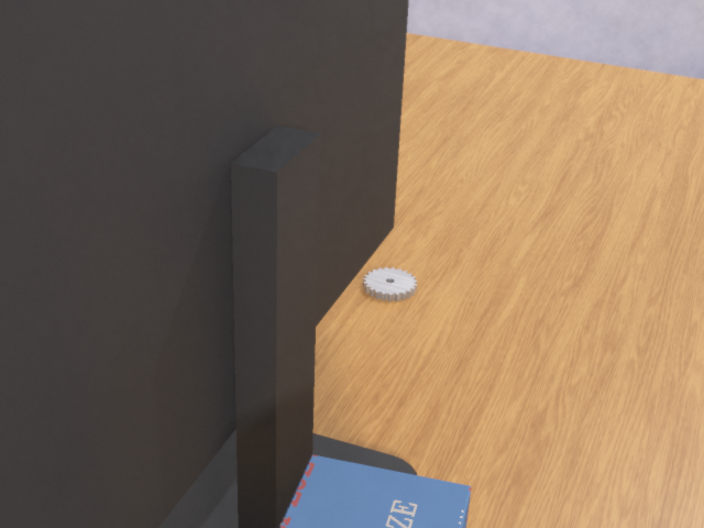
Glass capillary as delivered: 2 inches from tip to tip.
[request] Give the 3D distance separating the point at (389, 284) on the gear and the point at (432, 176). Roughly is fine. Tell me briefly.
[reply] 10 inches
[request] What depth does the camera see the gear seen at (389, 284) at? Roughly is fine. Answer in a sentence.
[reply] I'd estimate 37 inches.
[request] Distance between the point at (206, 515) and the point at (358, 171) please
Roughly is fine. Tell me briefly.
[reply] roughly 10 inches
